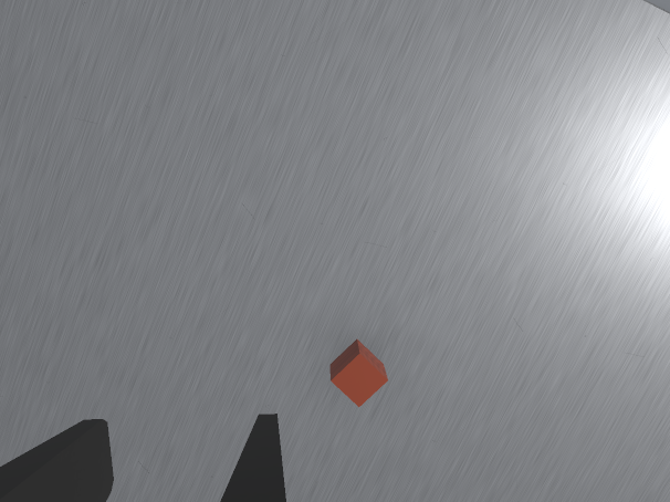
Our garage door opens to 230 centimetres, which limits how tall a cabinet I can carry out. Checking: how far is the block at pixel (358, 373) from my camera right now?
Estimated at 35.4 centimetres.
